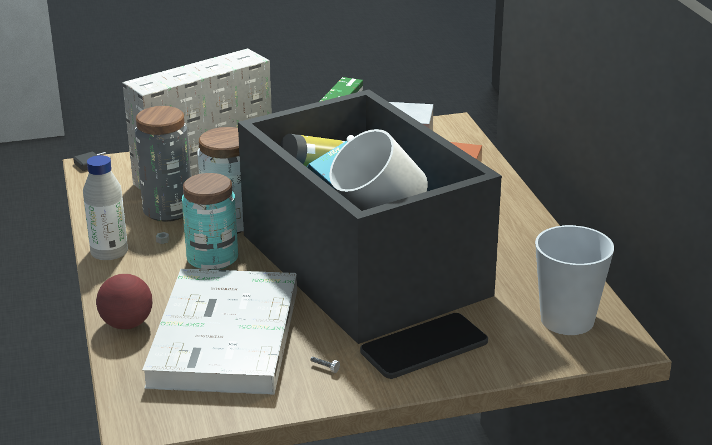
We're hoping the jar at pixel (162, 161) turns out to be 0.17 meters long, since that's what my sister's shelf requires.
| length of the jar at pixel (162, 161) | 0.16 meters |
